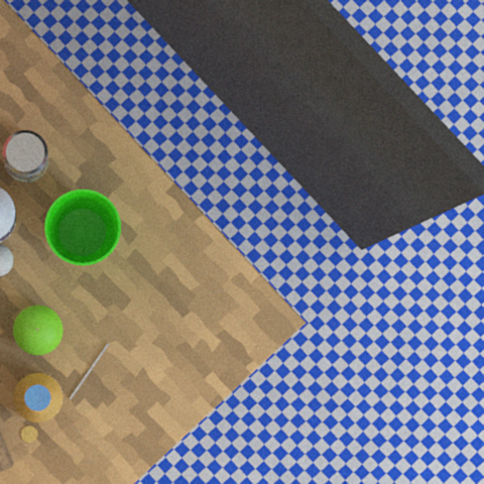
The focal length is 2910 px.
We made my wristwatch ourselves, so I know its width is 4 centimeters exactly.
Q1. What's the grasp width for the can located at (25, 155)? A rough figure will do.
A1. 5 centimeters or so.

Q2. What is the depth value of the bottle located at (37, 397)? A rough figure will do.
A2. About 334 centimeters from the camera.

